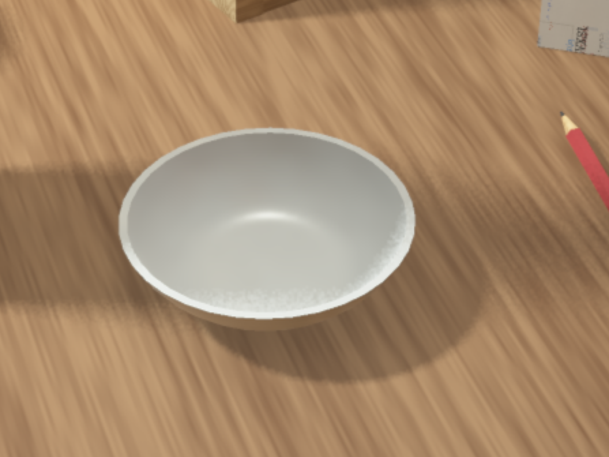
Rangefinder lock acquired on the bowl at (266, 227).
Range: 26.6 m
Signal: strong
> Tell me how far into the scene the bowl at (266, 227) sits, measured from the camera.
That 26.6 m doesn't fit this picture. I'd estimate 26.6 inches.
